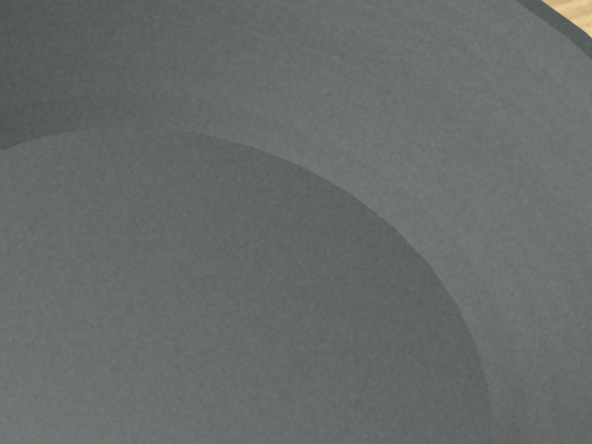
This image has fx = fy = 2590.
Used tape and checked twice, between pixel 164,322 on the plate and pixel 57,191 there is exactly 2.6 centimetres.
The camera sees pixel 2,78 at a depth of 36.9 centimetres.
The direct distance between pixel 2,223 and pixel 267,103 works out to 4.5 centimetres.
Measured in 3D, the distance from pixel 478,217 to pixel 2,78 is 7 centimetres.
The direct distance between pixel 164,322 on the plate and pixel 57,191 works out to 2.6 centimetres.
